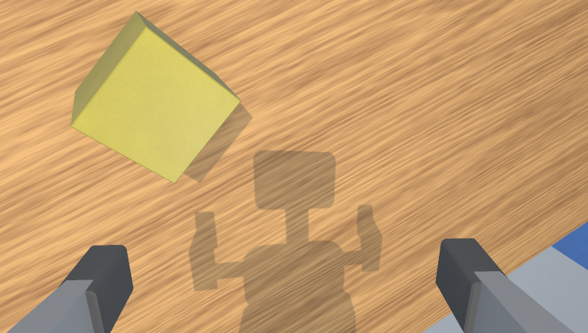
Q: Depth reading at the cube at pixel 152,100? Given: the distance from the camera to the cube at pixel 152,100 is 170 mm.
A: 170 mm
